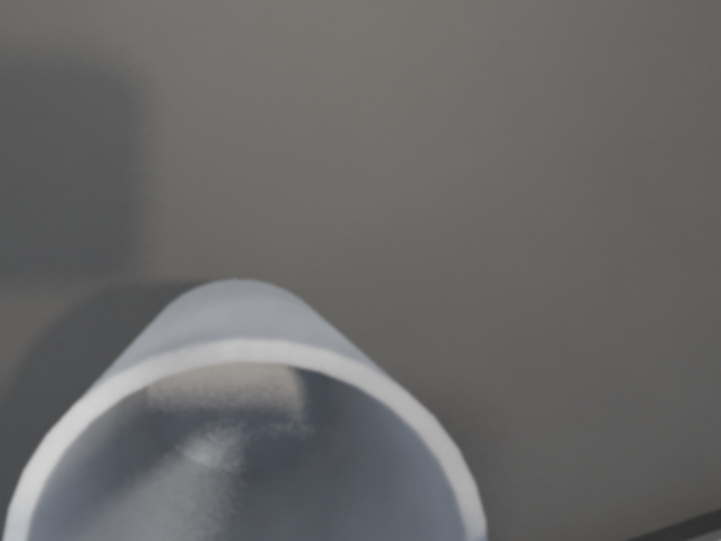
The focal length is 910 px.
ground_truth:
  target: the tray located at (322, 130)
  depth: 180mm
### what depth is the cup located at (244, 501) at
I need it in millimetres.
177

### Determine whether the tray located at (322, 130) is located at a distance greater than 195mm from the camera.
no

